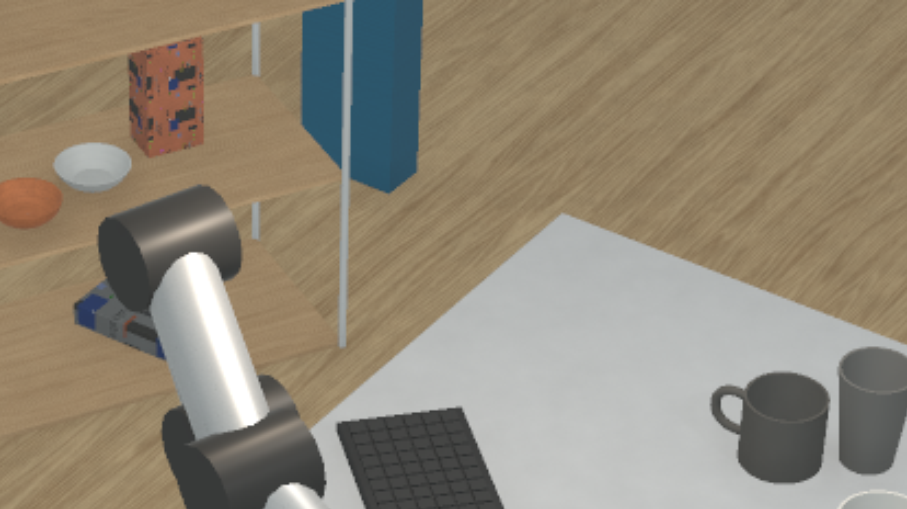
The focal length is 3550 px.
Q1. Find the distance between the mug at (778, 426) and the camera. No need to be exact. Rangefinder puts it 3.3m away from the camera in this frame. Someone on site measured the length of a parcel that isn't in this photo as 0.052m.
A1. 3.3m.

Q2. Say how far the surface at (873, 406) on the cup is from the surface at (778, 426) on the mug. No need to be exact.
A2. 0.1m.

